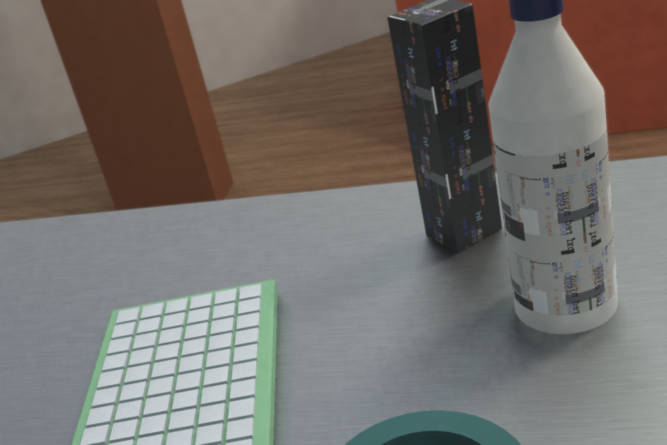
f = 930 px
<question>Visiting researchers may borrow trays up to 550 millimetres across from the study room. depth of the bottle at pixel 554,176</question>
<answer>549 millimetres</answer>
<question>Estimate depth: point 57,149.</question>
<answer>3161 millimetres</answer>
